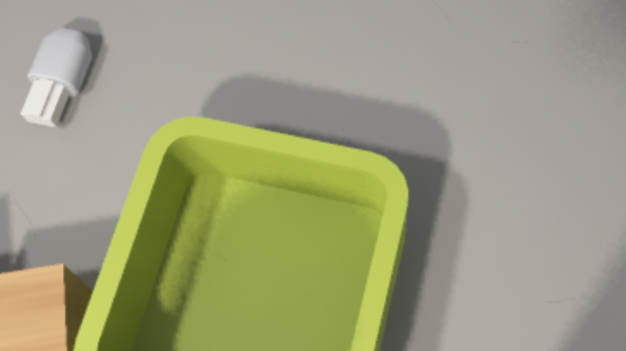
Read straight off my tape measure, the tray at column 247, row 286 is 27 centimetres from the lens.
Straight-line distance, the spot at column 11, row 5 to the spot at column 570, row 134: 19 centimetres.
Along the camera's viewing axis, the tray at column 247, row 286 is 27 centimetres out.
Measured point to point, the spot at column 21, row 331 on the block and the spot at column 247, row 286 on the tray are 6 centimetres apart.
